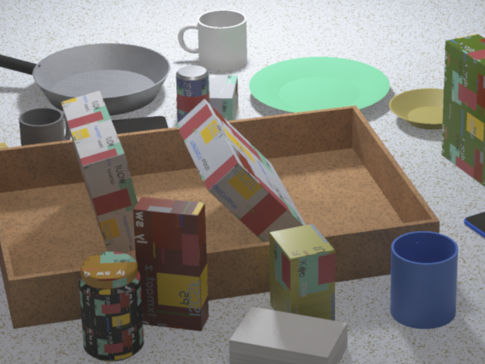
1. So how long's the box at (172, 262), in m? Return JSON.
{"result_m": 0.18}
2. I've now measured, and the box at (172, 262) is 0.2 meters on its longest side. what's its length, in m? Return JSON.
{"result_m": 0.2}
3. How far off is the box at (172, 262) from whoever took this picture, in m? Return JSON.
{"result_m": 2.41}
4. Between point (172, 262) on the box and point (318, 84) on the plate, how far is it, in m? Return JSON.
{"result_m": 0.9}
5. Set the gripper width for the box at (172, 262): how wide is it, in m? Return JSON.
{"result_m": 0.1}
